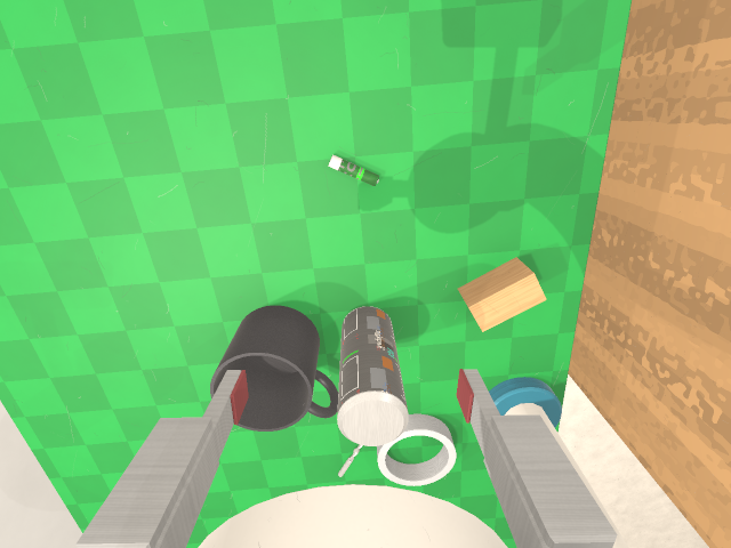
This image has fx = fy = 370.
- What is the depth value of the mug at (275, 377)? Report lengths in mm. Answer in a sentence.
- Along the camera's viewing axis, the mug at (275, 377) is 407 millimetres out.
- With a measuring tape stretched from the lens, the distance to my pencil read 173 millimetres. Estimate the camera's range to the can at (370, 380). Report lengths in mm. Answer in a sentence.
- Measured from the camera, the can at (370, 380) is 276 millimetres away.
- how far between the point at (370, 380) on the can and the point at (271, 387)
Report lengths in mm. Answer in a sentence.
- A string stretched from the point at (370, 380) on the can to the point at (271, 387) would measure 160 millimetres.
